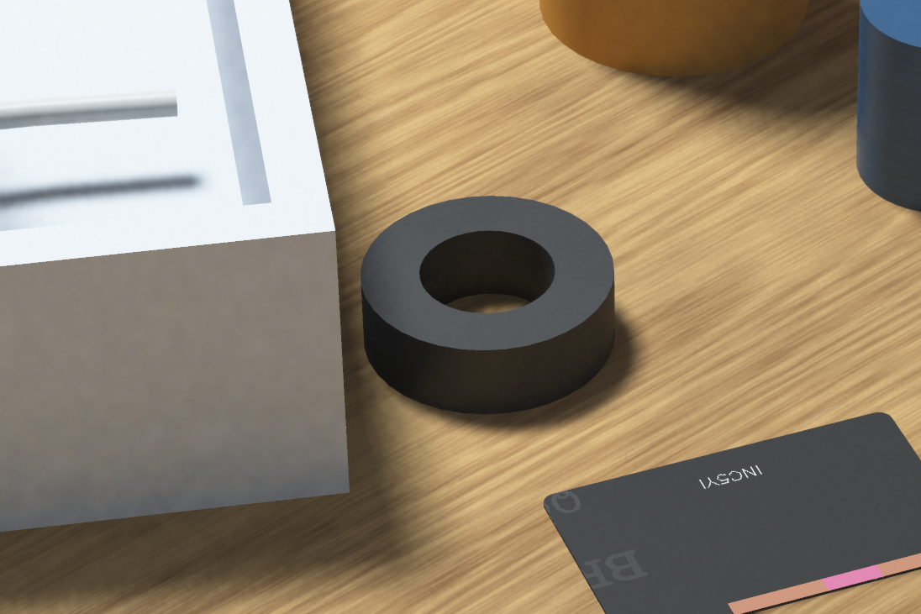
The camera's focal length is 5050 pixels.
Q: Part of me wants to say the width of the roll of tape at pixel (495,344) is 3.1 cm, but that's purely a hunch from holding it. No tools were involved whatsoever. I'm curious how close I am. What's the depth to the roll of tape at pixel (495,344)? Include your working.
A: Physical size ≈ 5.9 cm
Edge pixels: (362, 308), (614, 301)
Size in the image = √((614 - 362)² + (308 - 301)²) = 252 px
Distance from the camera = focal length · physical size / size in the image = 5050 · 5.9 / 252 = 118.2 cm
